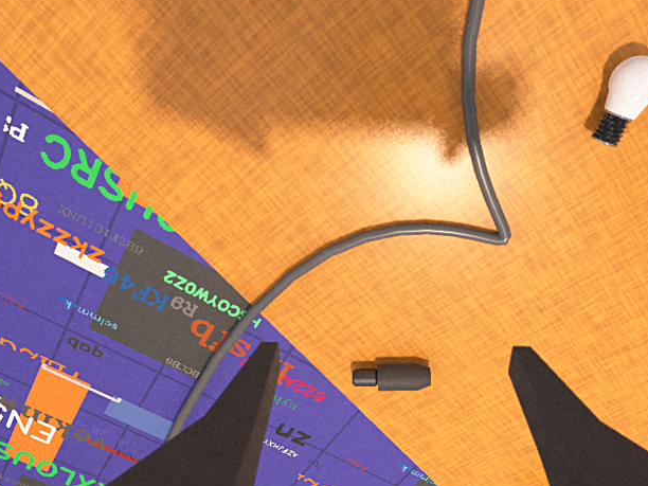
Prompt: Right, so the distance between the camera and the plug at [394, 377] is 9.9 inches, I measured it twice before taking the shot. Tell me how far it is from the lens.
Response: 9.9 inches

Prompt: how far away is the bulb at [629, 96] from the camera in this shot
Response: 6.8 inches

